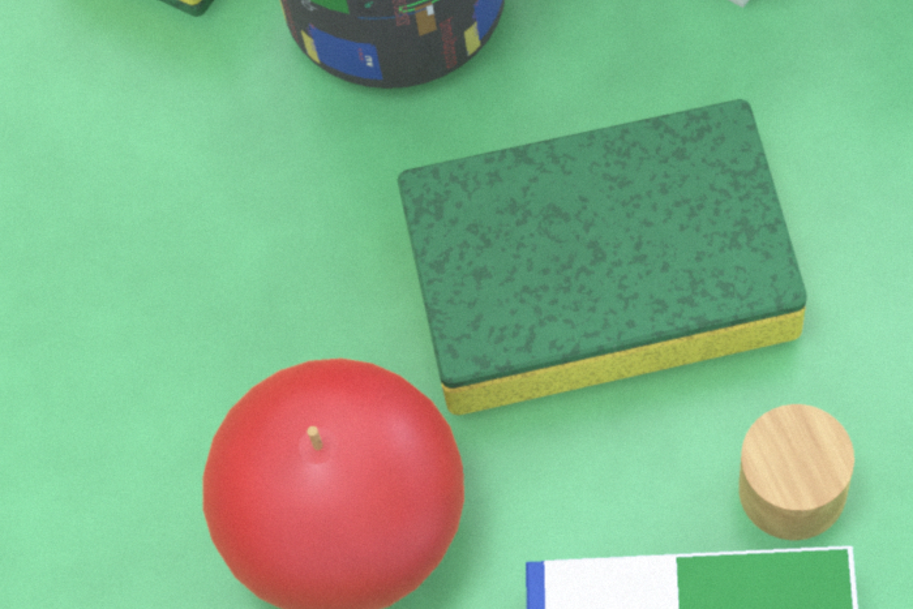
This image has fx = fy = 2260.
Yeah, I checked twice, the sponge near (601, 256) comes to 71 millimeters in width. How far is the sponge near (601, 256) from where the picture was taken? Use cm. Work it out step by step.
Physical size ≈ 7.1 cm (as stated)
Edge pixels: (579, 133), (631, 375)
Apparent size = √((631 − 579)² + (375 − 133)²) = 248 px
Depth = focal length × physical size ÷ apparent size = 2260 × 7.1 ÷ 248 = 64.7 cm
